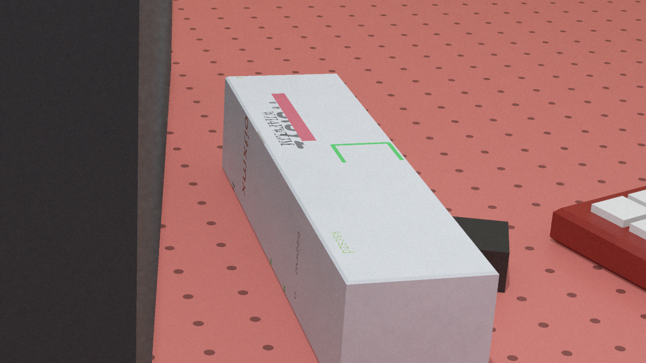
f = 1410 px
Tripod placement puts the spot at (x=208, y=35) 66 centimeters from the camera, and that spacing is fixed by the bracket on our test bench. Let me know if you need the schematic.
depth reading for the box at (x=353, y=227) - 38.6 centimeters.
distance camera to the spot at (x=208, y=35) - 66 centimeters.
